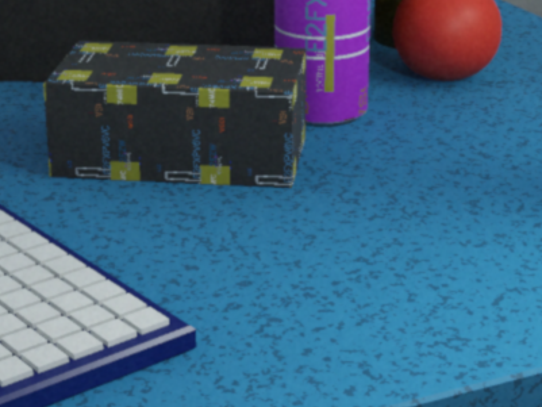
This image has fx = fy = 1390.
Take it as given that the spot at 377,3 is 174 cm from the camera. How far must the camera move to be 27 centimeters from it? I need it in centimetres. 147
